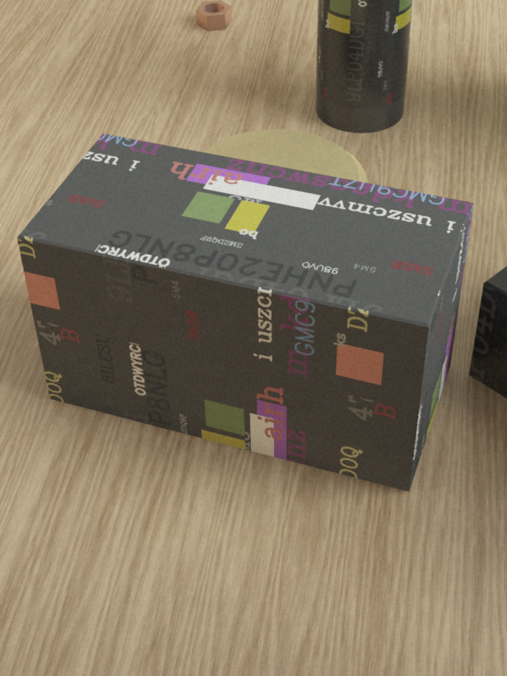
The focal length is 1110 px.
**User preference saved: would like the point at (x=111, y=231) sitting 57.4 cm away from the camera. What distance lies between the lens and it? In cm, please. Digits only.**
39.7

